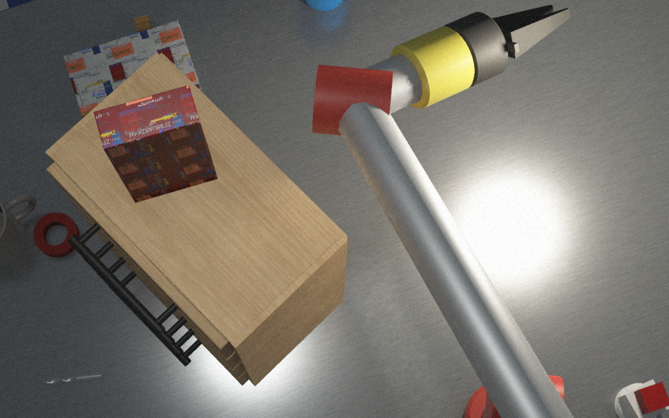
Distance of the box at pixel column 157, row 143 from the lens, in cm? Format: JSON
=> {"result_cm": 114.7}
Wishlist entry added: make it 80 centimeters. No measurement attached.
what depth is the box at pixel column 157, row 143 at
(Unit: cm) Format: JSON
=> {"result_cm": 114.7}
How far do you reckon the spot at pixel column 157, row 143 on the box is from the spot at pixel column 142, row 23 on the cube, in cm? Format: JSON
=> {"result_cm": 60.4}
